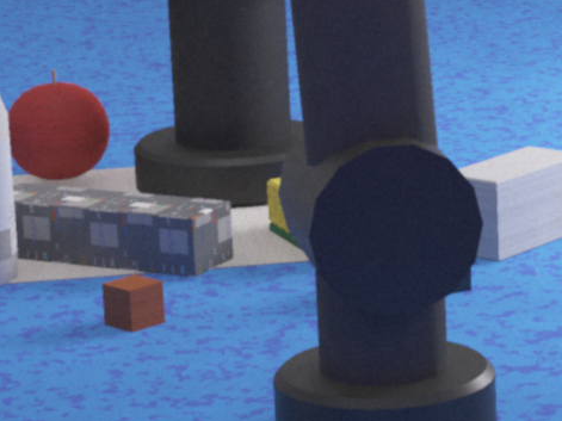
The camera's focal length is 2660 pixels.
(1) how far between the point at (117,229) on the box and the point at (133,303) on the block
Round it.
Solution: 14cm
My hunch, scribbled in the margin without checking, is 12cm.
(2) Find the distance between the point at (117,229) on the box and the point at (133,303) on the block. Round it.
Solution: 14cm
